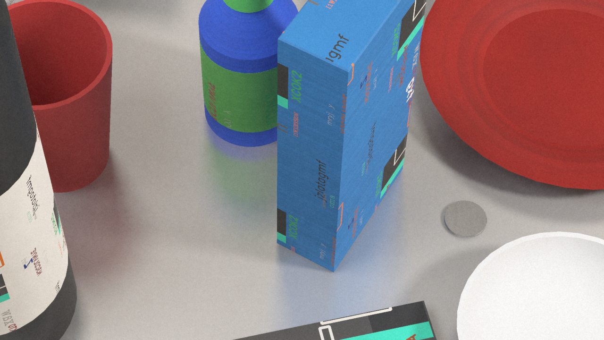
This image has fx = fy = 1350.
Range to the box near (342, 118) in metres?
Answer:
0.645 metres
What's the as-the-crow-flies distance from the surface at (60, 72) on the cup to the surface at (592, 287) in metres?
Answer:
0.33 metres
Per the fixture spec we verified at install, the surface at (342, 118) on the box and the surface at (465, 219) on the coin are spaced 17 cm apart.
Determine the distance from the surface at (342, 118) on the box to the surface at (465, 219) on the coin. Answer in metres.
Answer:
0.17 metres
